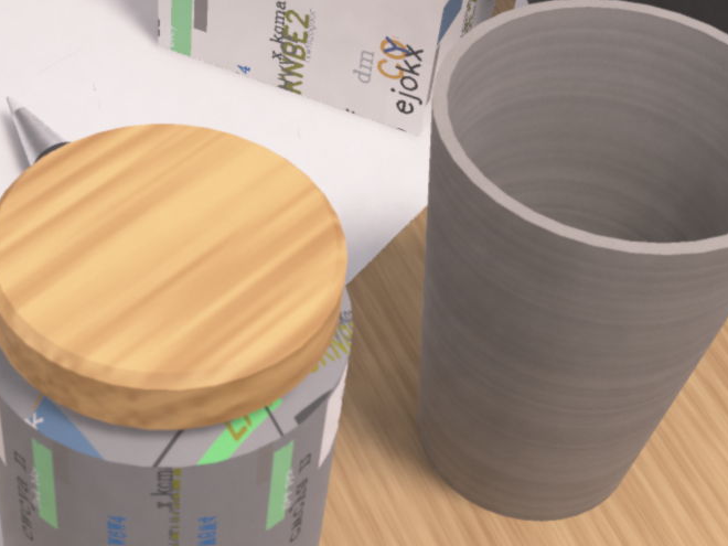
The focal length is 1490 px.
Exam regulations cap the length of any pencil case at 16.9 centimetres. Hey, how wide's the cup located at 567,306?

7.3 centimetres

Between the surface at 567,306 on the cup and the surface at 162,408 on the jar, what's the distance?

9.6 centimetres

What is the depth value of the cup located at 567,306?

30 centimetres

